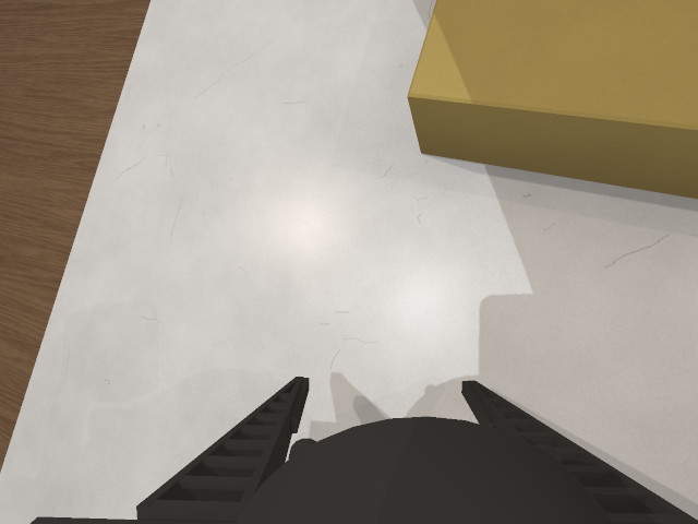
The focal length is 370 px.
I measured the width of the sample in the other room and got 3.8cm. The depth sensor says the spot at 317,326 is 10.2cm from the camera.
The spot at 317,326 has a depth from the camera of 10.2cm.
